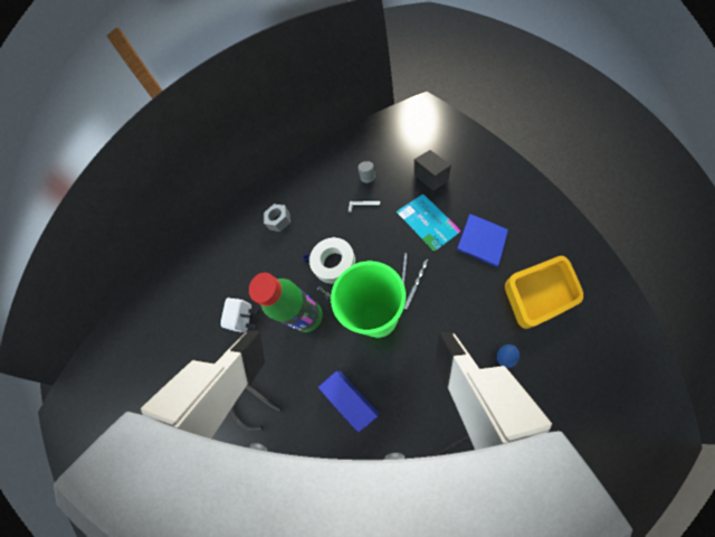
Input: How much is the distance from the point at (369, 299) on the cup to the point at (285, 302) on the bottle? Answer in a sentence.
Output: Measured point to point, the point at (369, 299) on the cup and the point at (285, 302) on the bottle are 11 cm apart.
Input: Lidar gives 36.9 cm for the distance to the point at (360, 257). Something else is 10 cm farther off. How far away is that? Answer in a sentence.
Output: Going by the figure you gave, it's 46.9 cm.
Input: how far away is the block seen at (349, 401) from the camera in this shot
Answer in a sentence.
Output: The camera is separated from the block seen at (349, 401) by 27.7 cm.
